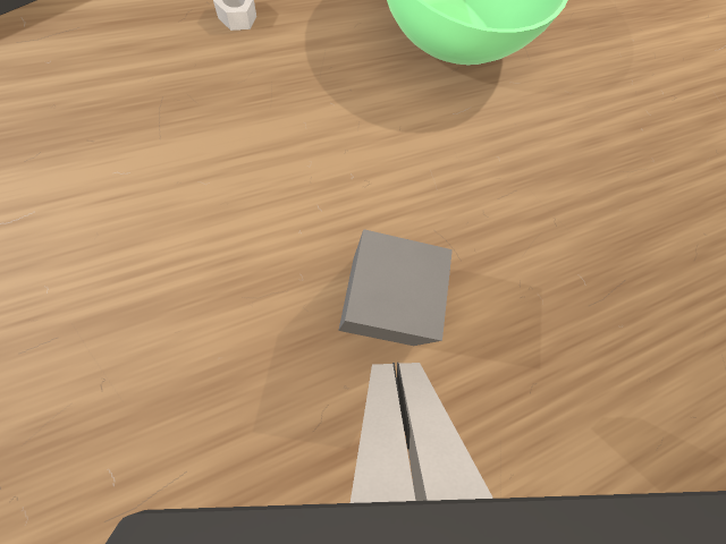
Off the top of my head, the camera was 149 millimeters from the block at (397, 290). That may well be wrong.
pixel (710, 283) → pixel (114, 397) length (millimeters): 415
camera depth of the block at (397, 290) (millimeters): 162
